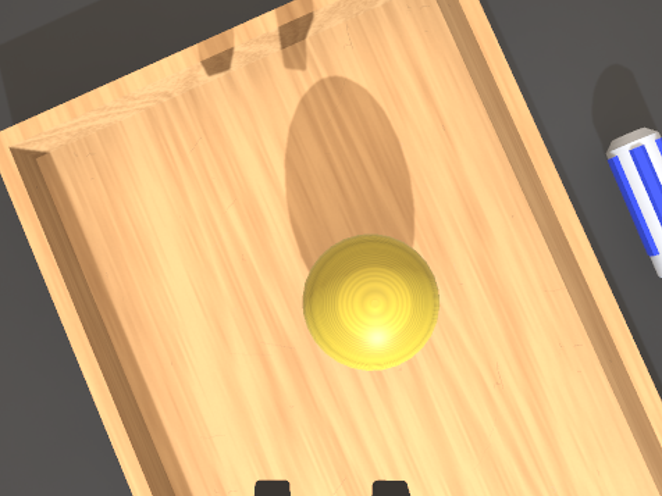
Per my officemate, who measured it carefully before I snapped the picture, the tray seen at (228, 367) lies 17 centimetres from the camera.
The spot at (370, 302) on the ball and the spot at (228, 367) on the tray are 5.2 centimetres apart.
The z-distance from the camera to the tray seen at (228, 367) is 17 centimetres.
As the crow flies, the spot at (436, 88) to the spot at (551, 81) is 3.2 centimetres.
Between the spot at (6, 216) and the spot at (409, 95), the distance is 11.7 centimetres.
